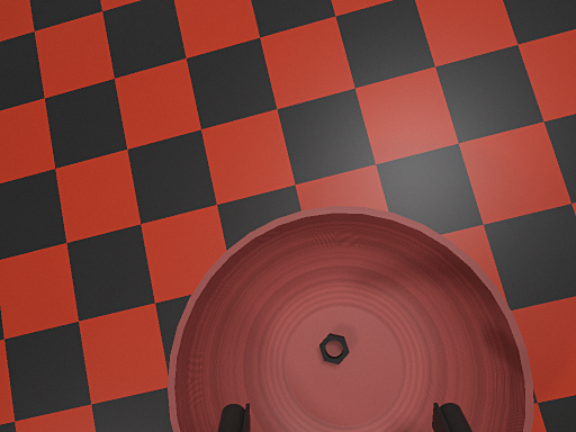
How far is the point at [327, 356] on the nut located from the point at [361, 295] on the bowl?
34 millimeters

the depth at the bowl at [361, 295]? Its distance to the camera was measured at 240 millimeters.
240 millimeters

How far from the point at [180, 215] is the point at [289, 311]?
80 millimeters

